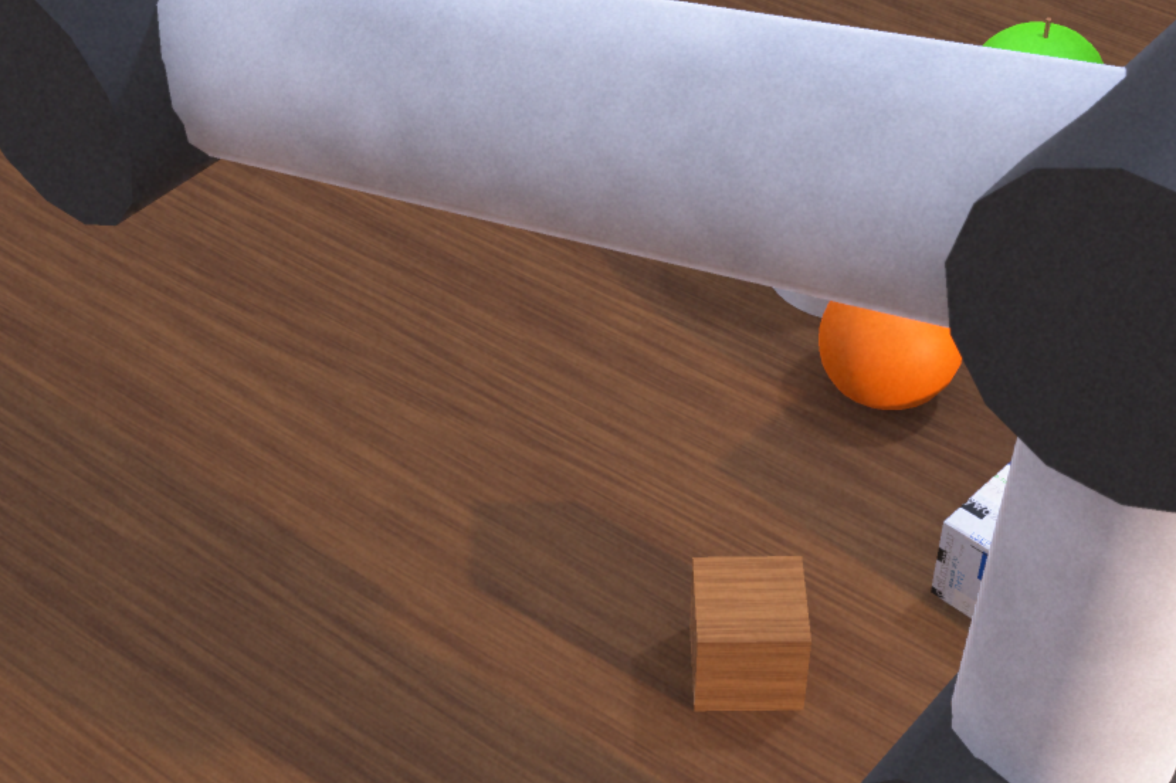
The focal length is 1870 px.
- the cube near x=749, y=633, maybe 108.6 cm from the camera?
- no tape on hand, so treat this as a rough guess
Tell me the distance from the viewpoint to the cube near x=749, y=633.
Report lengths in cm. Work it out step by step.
Physical span ≈ 4.5 cm
Opposite edges: (690, 633), (809, 633)
Apparent span = 809 - 690 = 119 px
Distance from the camera = focal length × physical span / apparent span = 1870 × 4.5 / 119 = 70.7 cm
